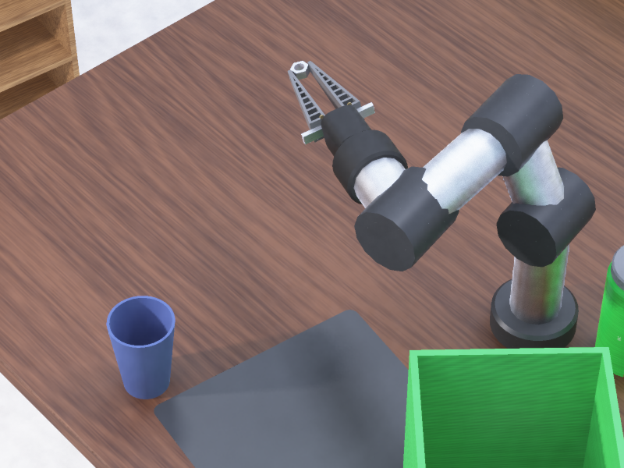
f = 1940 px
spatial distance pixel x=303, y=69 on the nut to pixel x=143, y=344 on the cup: 0.4 meters.
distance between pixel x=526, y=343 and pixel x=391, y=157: 0.3 meters.
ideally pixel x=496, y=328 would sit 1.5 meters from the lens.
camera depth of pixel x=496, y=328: 2.2 meters.
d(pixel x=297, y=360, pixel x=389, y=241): 0.3 meters.
